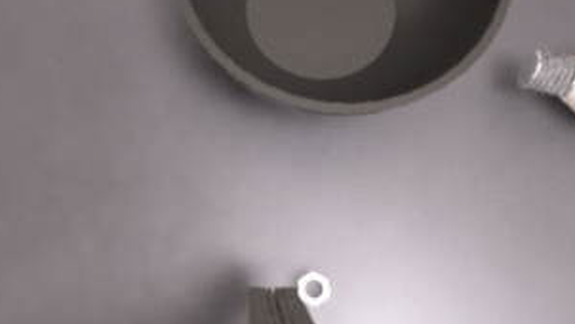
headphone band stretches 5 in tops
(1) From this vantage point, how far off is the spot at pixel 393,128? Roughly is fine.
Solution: 8 in
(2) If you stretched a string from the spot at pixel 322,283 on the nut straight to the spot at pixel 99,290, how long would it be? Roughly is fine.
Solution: 3 in
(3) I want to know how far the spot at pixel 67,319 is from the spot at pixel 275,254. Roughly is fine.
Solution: 3 in
